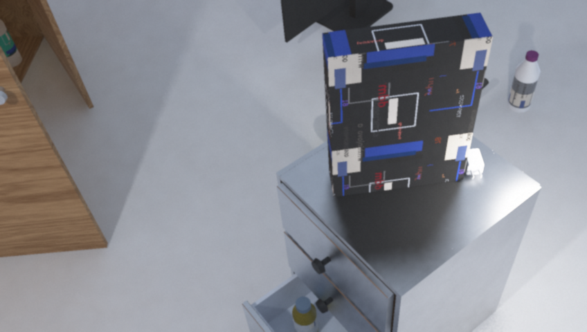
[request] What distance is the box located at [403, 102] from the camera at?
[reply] around 865 millimetres
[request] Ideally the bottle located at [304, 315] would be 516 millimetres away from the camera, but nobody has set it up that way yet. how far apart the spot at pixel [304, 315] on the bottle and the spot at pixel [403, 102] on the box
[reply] around 534 millimetres
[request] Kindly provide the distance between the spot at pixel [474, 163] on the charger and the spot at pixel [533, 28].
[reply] around 1071 millimetres
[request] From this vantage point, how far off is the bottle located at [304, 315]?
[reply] around 1218 millimetres
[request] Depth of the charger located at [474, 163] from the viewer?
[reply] around 1004 millimetres
